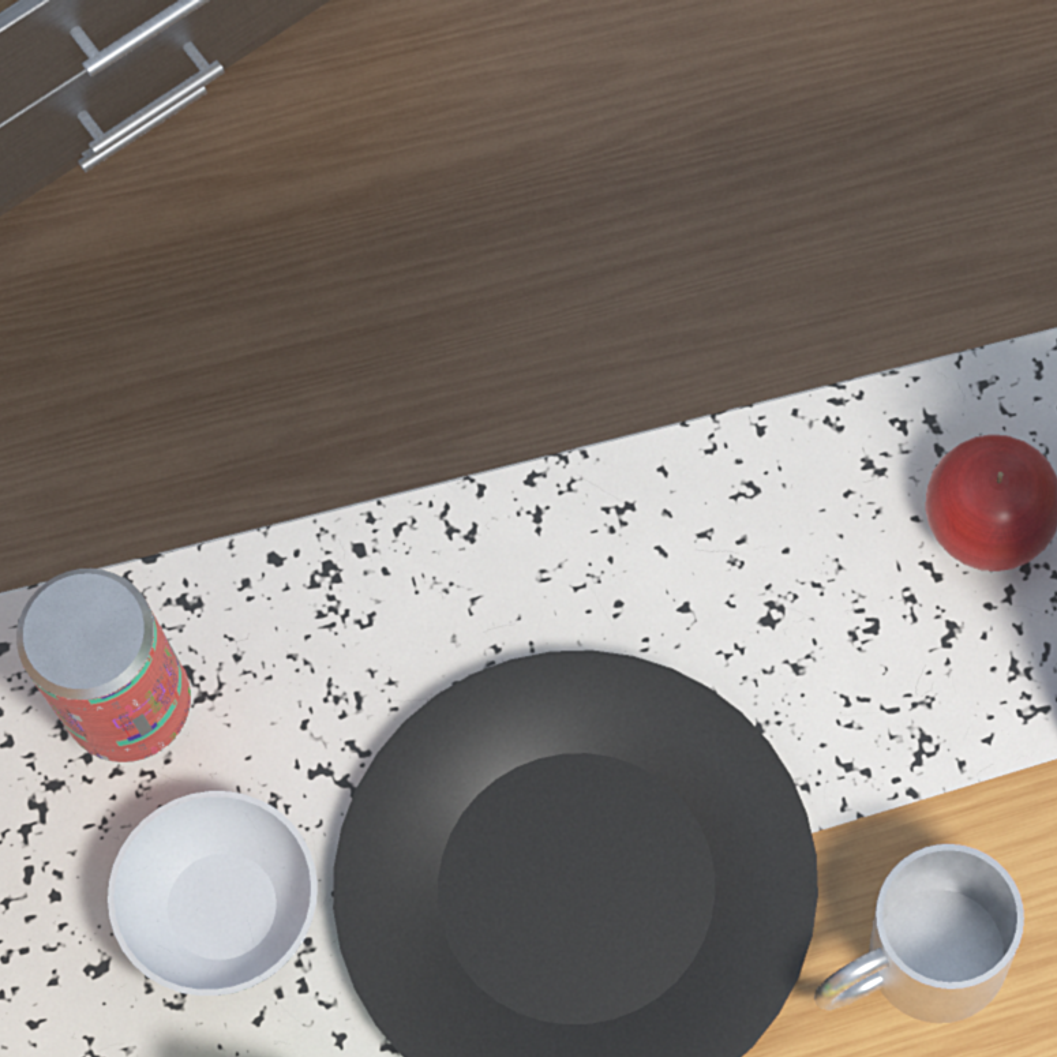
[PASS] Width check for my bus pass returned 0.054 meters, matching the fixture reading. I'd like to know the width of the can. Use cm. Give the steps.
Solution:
Distance from the camera: about 155.1 cm
Edge pixels: (49, 703), (160, 628)
Span in the image = sqrt((160 - 49)^2 + (703 - 628)^2) = 134 px
Focal length: about 3250 px
True span = distance from the camera * span in the image / focal length = 155.1 * 134 / 3250 = 6.4 cm
